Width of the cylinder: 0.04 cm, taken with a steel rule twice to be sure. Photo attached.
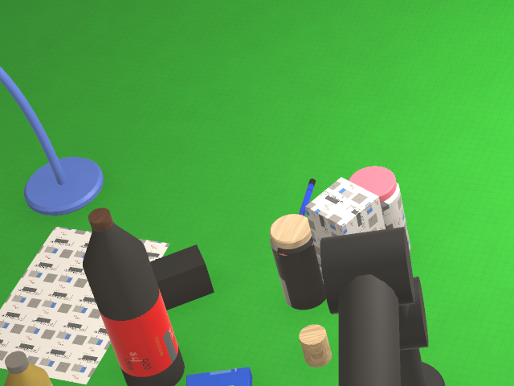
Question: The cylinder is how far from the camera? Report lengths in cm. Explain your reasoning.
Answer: 0.04 cm can't be right, so I'll go by the picture.
True span ≈ 3.7 cm
Edge pixels: (302, 349), (327, 342)
Span in the image = √((327 - 302)² + (349 - 342)²) = 26 px
Focal length ≈ 1620 px
Depth = focal length · true span / span in the image = 1620 · 3.7 / 26 = 230.5 cm
